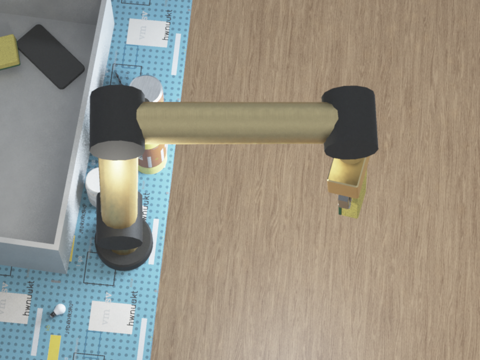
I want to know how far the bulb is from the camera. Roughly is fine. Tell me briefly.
Somewhere near 3.1 m.
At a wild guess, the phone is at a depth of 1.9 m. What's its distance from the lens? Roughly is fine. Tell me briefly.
The depth is 3.3 m.
